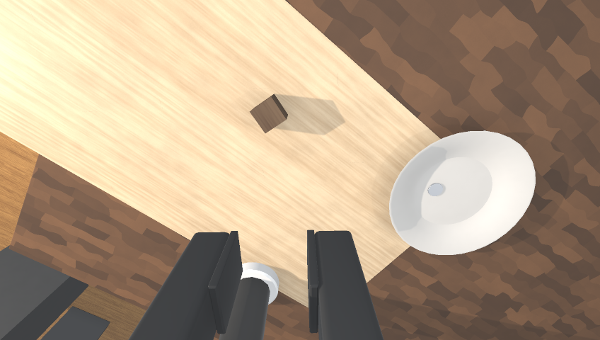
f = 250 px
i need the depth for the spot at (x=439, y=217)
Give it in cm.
39.8
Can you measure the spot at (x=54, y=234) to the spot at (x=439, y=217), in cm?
63.4
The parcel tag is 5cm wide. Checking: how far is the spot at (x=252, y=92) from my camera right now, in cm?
33.4
